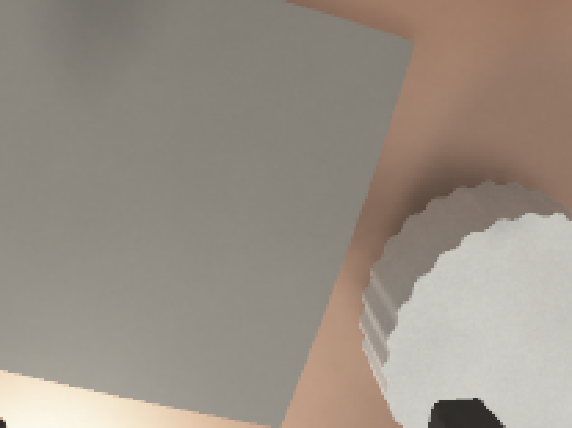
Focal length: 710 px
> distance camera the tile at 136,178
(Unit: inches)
Roughly 5.3 inches.
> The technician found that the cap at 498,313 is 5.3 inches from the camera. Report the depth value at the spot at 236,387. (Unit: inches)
Roughly 6 inches.
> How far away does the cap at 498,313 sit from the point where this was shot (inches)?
5.3 inches.
